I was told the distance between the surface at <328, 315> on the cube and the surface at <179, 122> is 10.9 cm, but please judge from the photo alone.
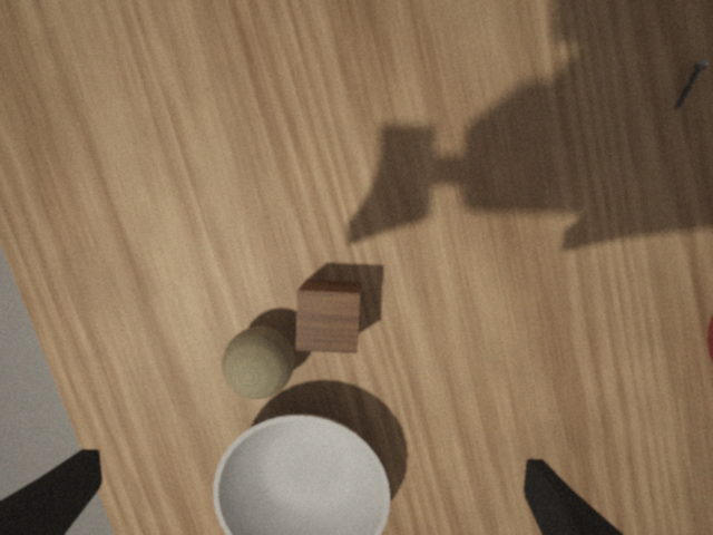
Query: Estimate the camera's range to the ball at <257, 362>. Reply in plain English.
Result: The range from the camera to the ball at <257, 362> is 20.2 cm.
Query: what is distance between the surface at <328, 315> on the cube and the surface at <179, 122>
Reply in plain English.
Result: The segment joining the surface at <328, 315> on the cube and the surface at <179, 122> has a length of 13.9 cm.
